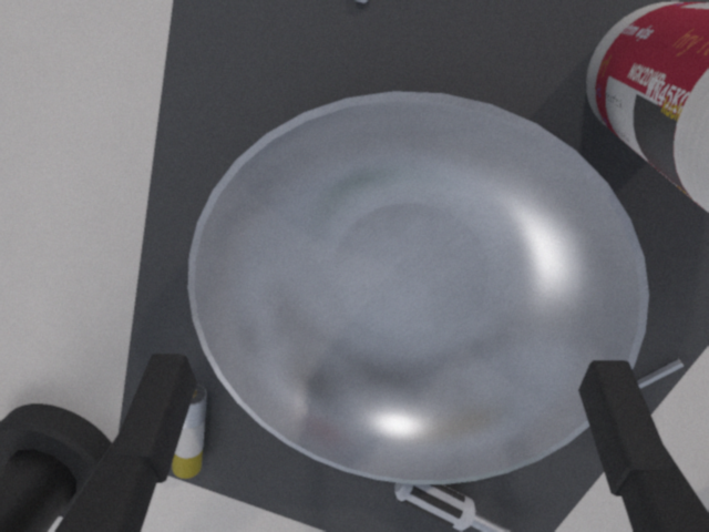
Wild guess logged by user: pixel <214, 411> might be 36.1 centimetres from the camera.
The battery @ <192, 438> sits 32.3 centimetres from the camera.
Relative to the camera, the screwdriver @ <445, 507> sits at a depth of 31.2 centimetres.
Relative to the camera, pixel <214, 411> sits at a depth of 33.3 centimetres.
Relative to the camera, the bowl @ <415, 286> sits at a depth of 26.5 centimetres.
